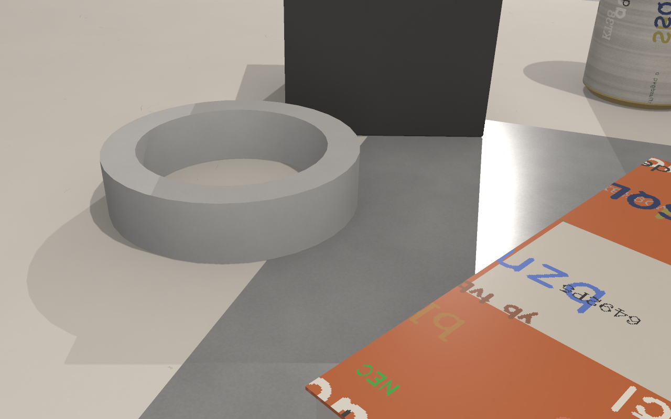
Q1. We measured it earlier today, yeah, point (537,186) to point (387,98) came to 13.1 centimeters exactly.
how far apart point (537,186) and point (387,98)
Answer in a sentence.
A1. The direct distance between point (537,186) and point (387,98) works out to 13.1 centimeters.

